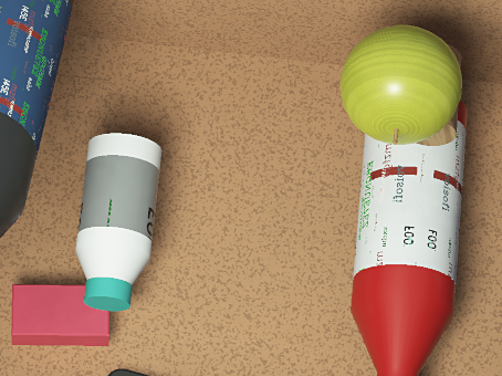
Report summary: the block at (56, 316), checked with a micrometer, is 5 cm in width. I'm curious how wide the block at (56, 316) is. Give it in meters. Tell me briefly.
I'll go with the given 0.05 meters.
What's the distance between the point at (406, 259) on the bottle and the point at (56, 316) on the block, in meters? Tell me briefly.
I get 0.29 meters.
